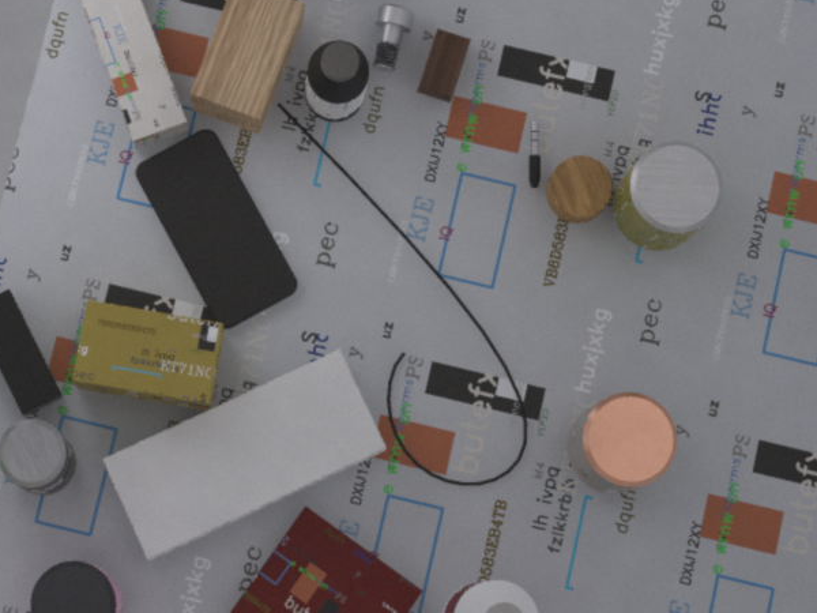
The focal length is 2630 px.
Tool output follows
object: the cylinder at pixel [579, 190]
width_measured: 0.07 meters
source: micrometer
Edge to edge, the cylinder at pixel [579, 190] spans 0.07 meters.
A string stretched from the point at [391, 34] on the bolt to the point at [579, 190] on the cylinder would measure 0.25 meters.
